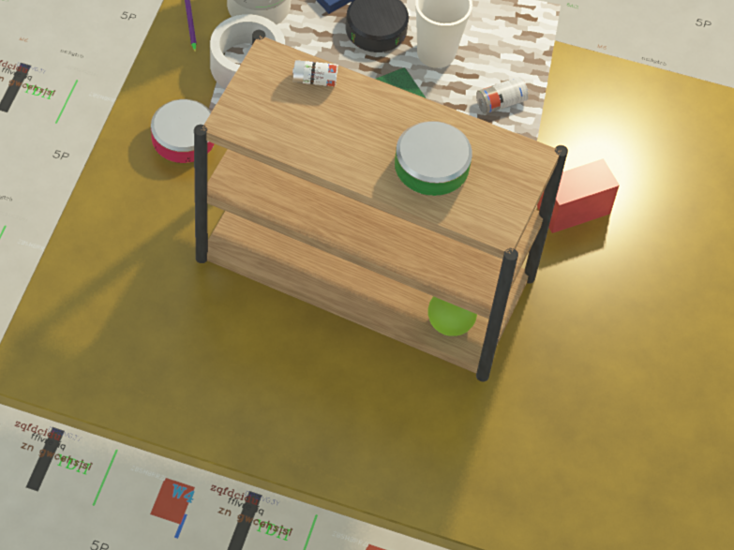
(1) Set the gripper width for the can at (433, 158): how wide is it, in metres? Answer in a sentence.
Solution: For the can at (433, 158), the width is 0.08 m.
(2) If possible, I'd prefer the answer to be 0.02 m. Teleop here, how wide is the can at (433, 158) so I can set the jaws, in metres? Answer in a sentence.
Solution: The true width of the can at (433, 158) is 0.08 m.
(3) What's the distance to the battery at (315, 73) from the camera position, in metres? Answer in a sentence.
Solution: The distance from the camera to the battery at (315, 73) is 2.27 m.
